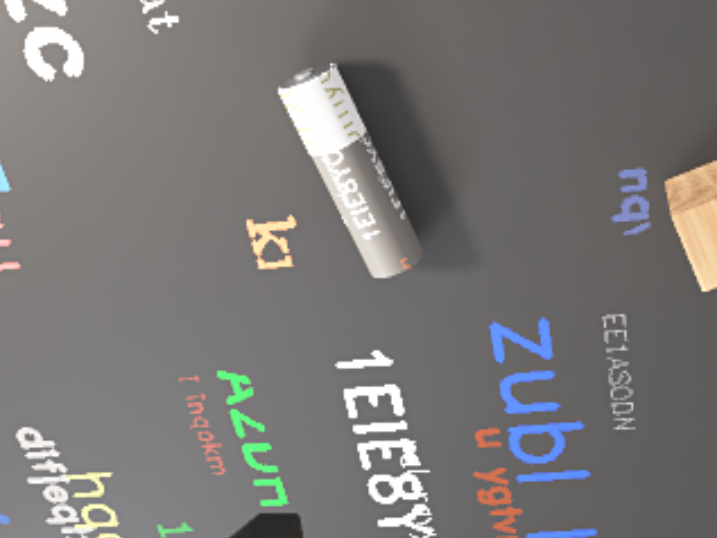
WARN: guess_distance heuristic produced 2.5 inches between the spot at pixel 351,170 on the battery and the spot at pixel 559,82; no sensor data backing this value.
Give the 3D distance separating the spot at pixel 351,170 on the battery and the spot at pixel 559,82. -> 2.7 inches
